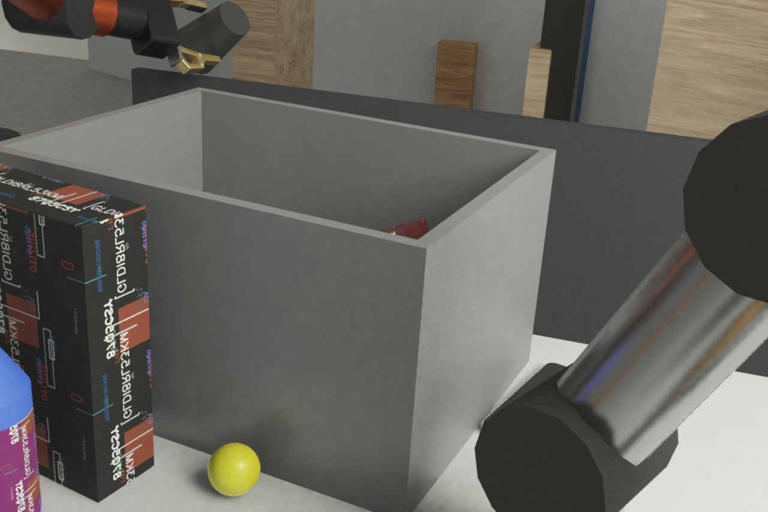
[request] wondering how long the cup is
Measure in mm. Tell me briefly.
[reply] Roughly 89 millimetres.
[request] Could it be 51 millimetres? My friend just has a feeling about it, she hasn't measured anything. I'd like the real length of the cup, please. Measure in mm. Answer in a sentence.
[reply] I'd put the cup at 89 millimetres.
